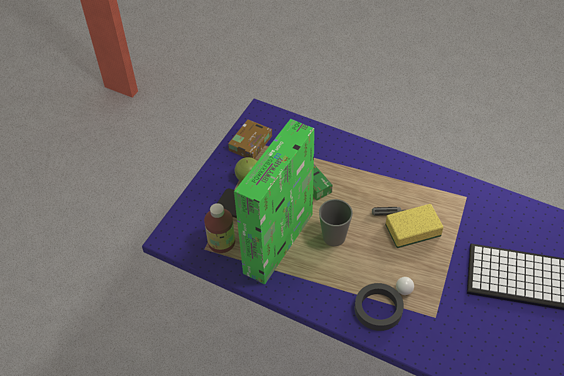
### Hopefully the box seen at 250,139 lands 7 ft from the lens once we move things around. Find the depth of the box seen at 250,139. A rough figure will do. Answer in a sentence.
The camera is 6 ft from the box seen at 250,139.

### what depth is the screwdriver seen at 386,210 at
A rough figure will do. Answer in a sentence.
It's 6 ft away.

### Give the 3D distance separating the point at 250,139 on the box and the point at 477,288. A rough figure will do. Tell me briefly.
roughly 2 ft

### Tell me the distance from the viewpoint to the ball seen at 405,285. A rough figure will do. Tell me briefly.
Maybe 5 ft.

